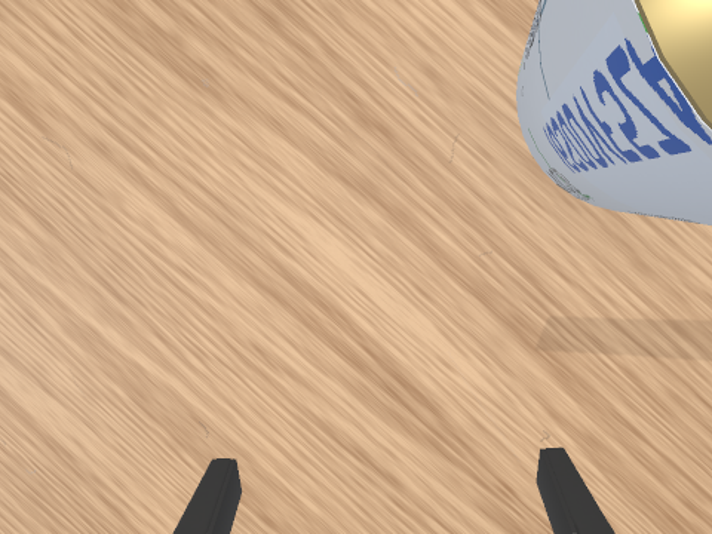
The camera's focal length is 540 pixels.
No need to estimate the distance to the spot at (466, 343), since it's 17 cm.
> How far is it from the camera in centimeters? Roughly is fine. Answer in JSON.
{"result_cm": 17}
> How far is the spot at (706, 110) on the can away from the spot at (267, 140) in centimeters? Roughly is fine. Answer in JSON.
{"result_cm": 15}
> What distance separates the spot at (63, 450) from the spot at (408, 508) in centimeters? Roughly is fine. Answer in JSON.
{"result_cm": 13}
